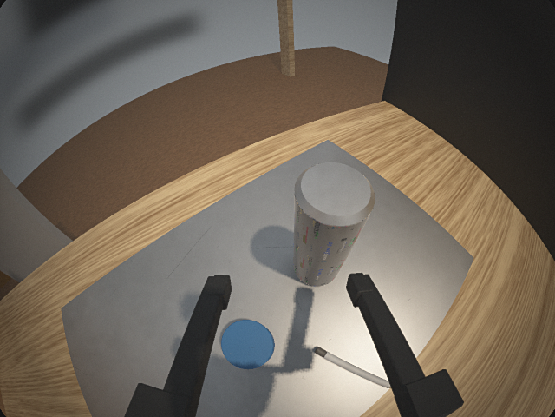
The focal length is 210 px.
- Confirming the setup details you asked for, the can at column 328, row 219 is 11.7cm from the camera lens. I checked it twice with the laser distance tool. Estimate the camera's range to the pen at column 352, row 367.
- 15.8cm
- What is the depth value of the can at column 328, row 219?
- 11.7cm
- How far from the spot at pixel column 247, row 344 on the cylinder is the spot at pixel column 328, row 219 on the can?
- 14.3cm
